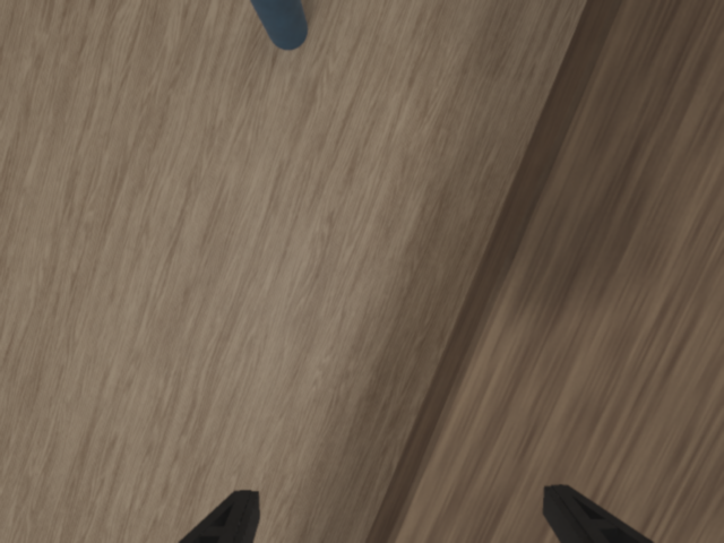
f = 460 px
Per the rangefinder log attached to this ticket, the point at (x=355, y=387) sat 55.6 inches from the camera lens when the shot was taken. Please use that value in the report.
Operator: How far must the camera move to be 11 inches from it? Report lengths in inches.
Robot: 44.6 inches
